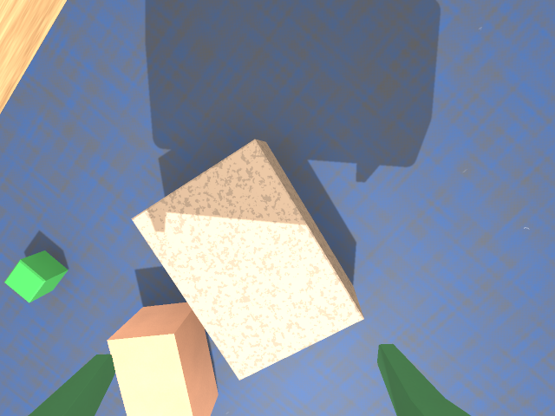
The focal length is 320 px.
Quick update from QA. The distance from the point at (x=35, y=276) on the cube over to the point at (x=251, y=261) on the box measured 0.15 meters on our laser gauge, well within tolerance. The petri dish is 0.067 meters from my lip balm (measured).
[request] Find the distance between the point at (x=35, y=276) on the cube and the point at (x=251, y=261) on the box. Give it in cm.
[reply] 15
